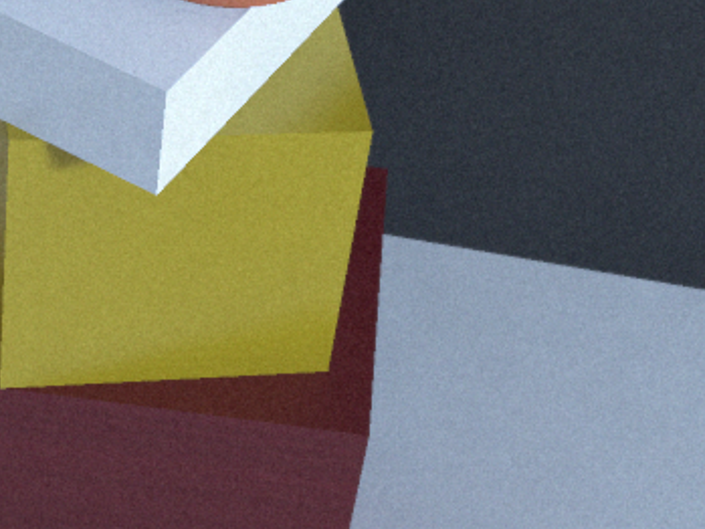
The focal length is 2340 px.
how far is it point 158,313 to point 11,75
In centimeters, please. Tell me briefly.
Close to 5 cm.
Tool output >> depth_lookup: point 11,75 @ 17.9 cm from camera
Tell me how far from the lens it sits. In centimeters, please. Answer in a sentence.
That's 17.9 cm.
